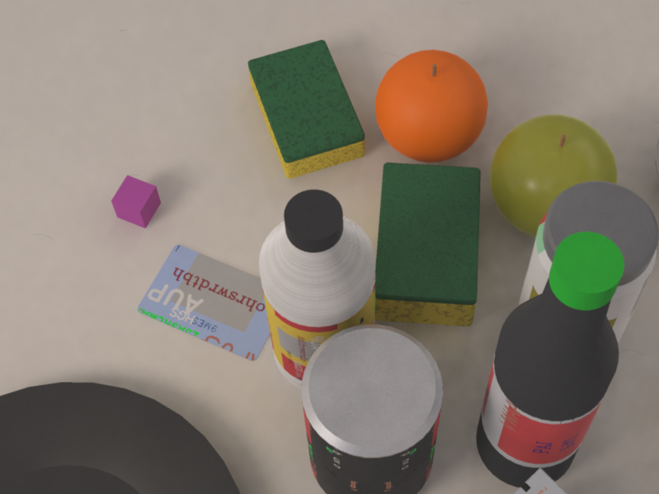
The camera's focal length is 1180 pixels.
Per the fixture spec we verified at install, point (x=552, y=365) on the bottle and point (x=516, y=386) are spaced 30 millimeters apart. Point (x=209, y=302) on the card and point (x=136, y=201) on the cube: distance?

84 millimeters.

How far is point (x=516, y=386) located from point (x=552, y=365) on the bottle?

30 millimeters.

